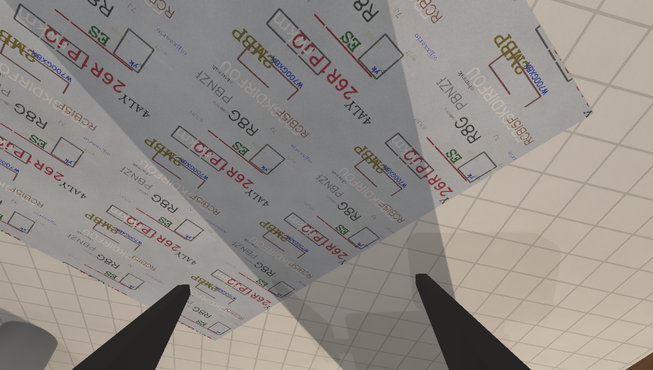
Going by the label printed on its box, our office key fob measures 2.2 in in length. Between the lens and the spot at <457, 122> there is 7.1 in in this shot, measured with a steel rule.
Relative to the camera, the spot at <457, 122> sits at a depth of 7.1 in.
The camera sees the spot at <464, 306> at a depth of 10.6 in.
